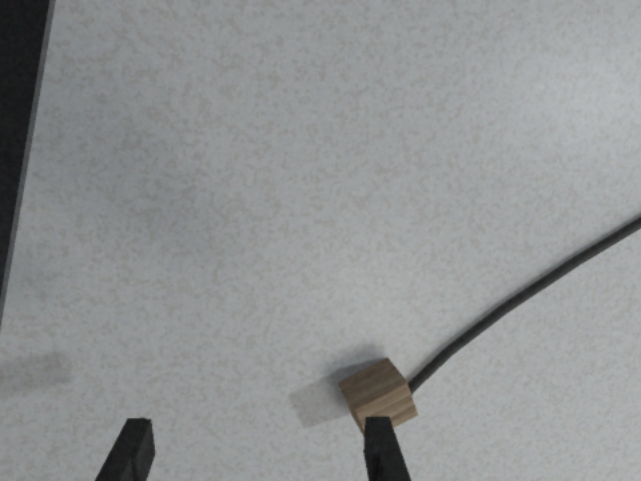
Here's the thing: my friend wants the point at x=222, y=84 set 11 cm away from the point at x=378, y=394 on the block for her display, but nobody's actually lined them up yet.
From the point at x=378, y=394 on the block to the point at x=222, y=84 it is 14 cm.
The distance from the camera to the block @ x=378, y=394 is 21 cm.
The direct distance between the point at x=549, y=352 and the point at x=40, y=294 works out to 23 cm.
